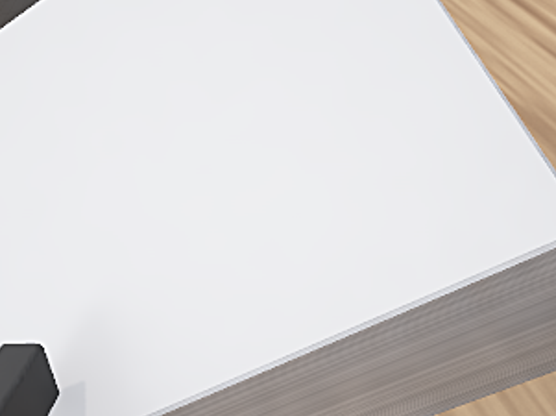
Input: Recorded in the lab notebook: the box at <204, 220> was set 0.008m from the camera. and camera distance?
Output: 0.008m can't be right. It looks like about 0.123m.
